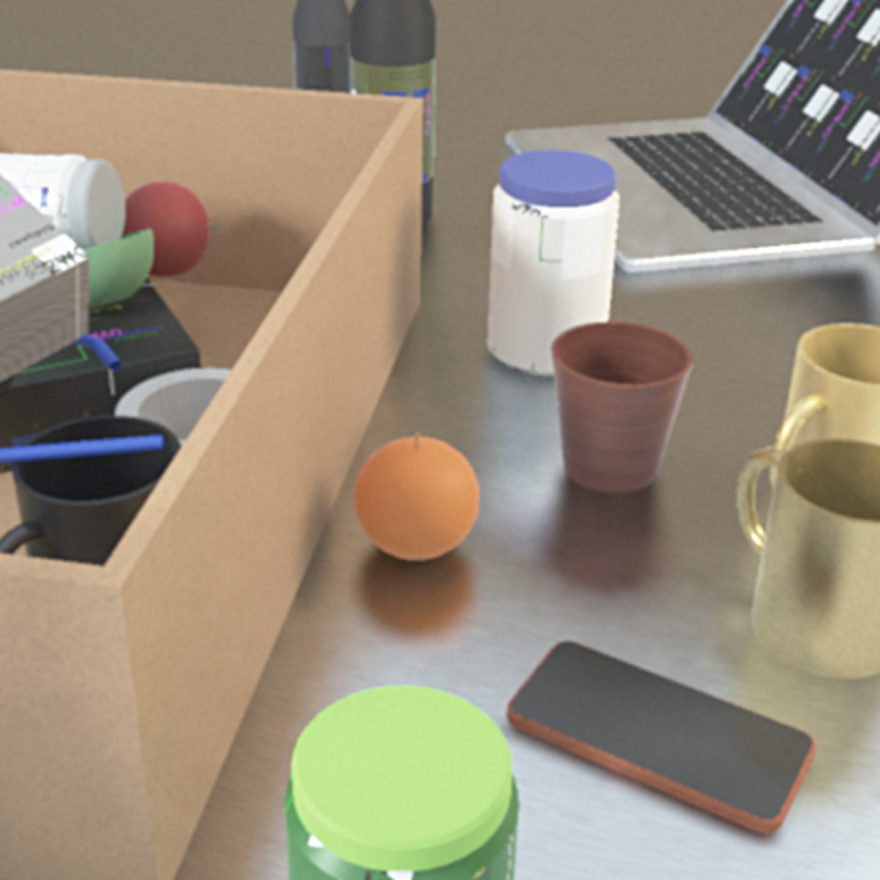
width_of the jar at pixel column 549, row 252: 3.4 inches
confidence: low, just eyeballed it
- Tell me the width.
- 3.3 inches
